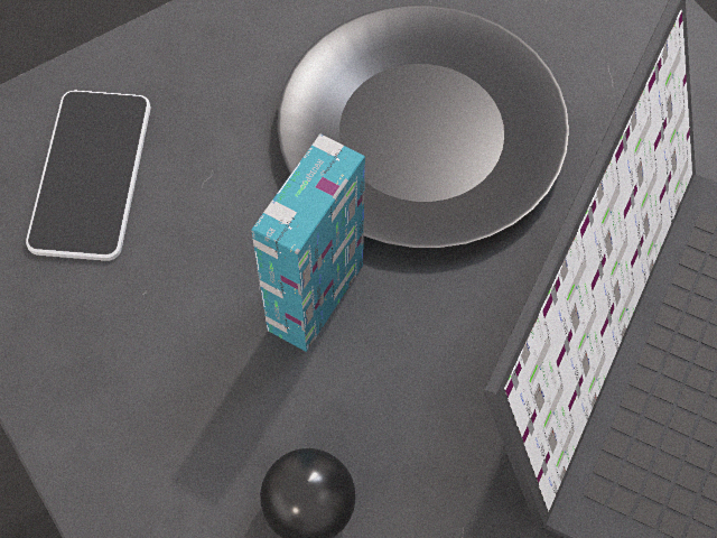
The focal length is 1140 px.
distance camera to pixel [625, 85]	39.4 in
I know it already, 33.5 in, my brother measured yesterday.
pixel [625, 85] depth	33.5 in
